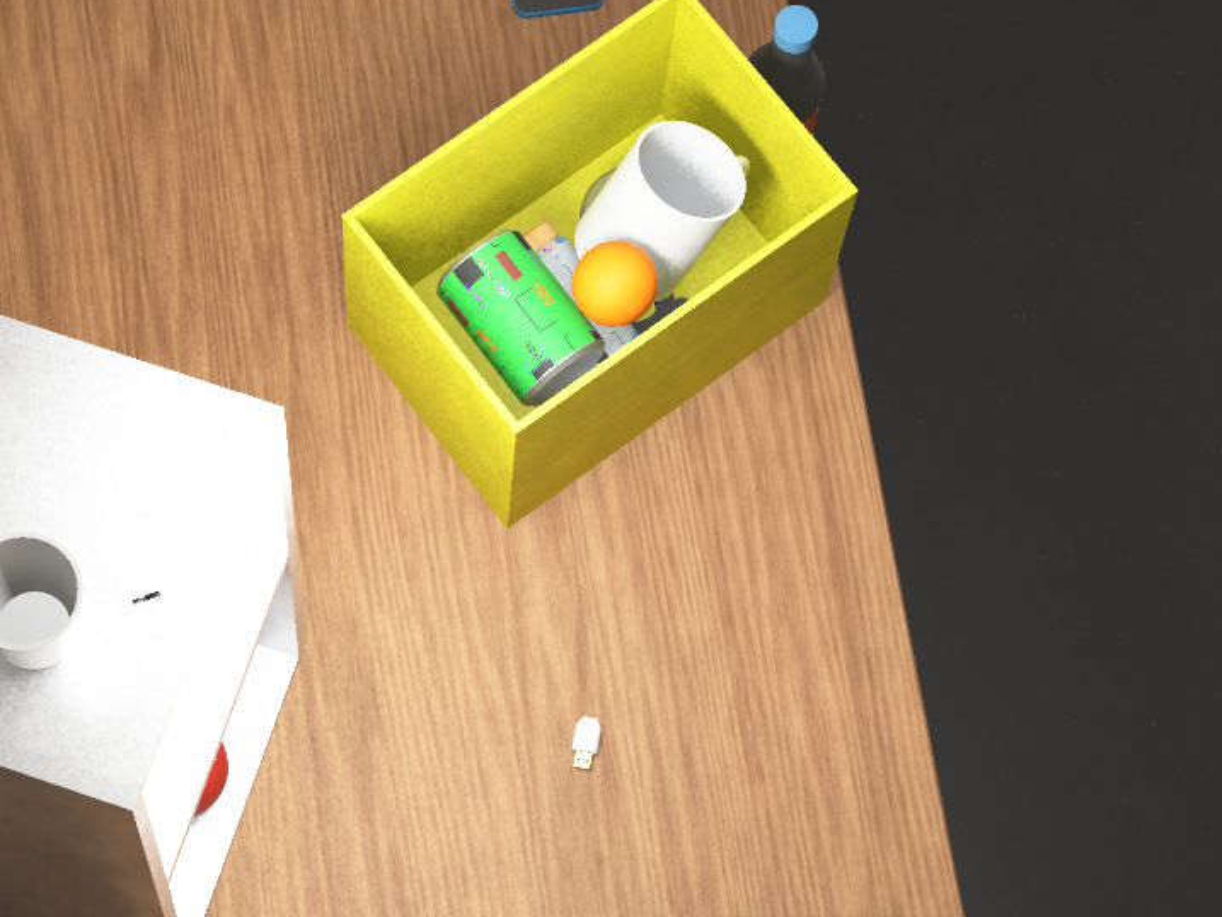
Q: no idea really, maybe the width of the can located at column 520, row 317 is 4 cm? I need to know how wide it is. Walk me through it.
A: Distance from the camera ≈ 268.2 cm
Endpoints: (479, 348), (560, 286)
Apparent size = √((560 - 479)² + (348 - 286)²) = 102 px
Focal length ≈ 3790 px
Physical size = distance from the camera × apparent size / focal length = 268.2 × 102 / 3790 = 7.2 cm
